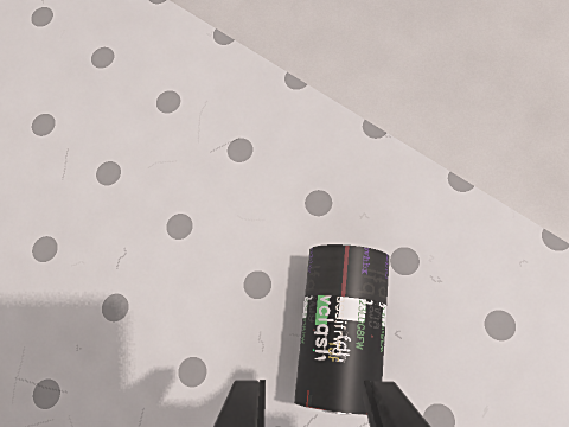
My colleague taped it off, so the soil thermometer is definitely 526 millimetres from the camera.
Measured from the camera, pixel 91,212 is 253 millimetres away.
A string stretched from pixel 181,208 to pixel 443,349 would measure 132 millimetres.
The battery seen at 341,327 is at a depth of 194 millimetres.
